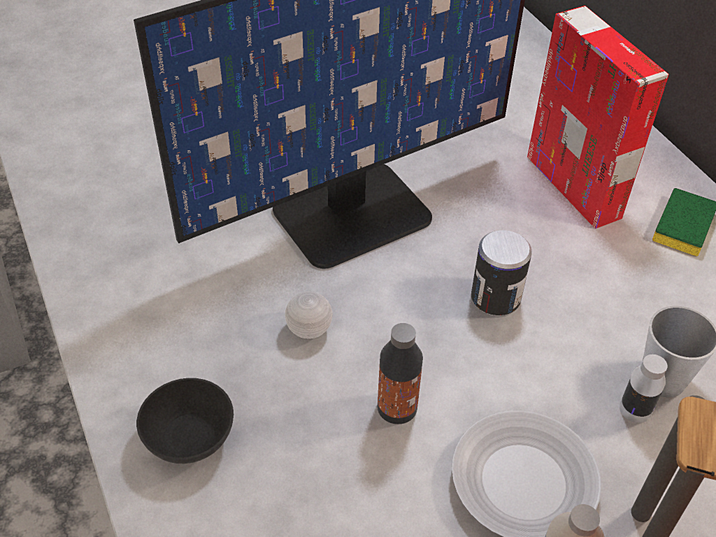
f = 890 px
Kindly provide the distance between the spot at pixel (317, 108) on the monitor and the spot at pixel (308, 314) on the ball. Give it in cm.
~28.7 cm.
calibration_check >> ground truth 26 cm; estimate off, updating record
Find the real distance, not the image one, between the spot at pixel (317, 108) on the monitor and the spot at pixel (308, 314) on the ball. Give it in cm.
26 cm.
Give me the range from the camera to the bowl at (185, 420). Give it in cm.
~106.4 cm.
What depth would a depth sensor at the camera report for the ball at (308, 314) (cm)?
~111.1 cm.
